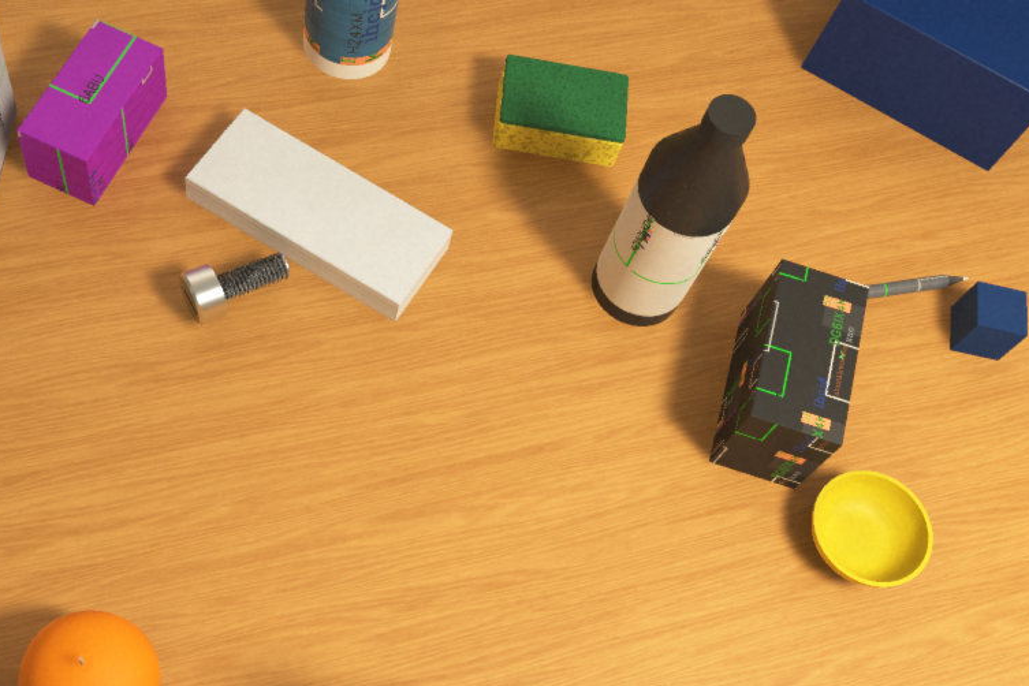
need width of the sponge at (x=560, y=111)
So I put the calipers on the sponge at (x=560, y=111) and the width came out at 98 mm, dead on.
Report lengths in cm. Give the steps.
True span = 9.8 cm, as given
So the width is 9.8 cm.
